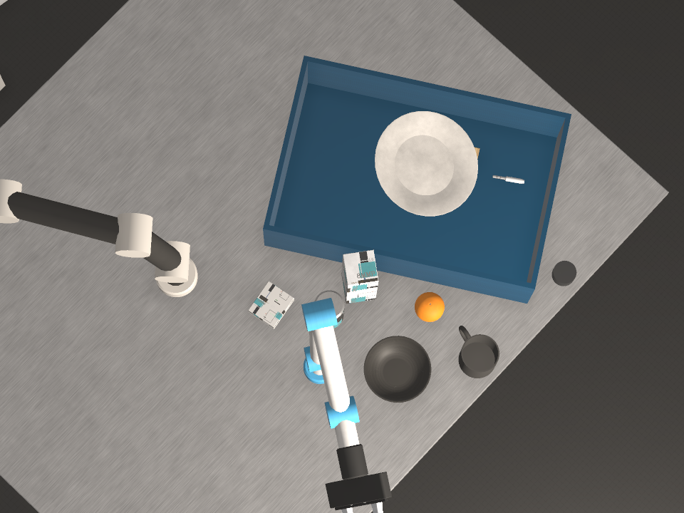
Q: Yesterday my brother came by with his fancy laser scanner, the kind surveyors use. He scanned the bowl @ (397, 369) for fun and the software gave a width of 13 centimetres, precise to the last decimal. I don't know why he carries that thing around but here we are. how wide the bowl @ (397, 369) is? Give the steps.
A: Real size ≈ 13.0 cm (from the question)
There's nothing to calculate: the width is 13.0 cm.
